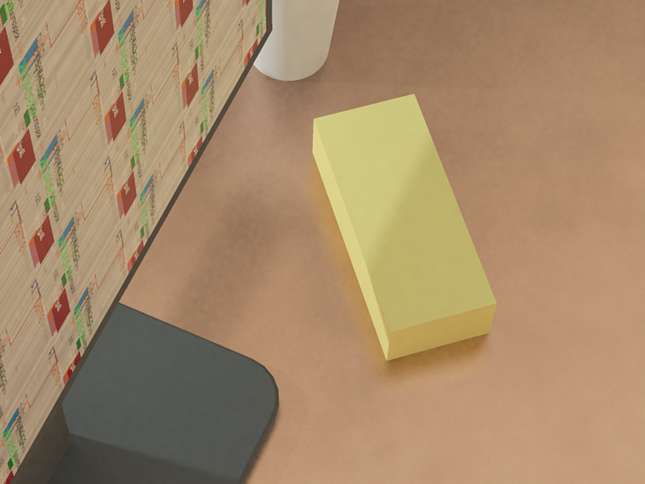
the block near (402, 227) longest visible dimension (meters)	0.142
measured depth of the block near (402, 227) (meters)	0.966
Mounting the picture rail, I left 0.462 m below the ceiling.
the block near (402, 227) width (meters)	0.066
